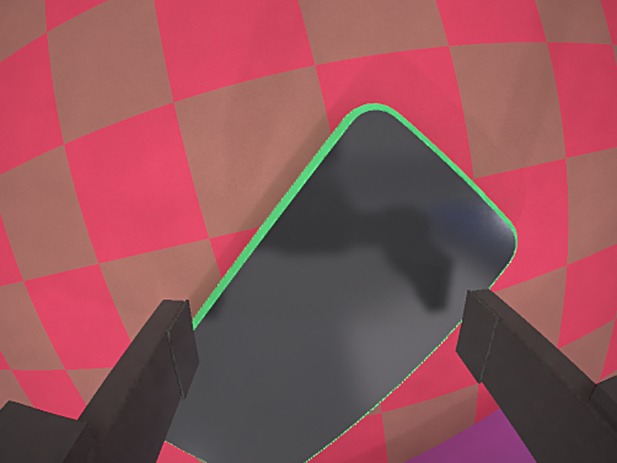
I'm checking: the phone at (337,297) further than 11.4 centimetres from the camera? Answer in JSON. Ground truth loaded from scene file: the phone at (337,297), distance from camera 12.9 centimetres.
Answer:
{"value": true}
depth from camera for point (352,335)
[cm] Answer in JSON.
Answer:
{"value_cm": 13.4}
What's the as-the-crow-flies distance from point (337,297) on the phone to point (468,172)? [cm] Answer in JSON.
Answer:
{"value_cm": 7.3}
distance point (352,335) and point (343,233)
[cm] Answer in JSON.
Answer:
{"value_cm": 4.3}
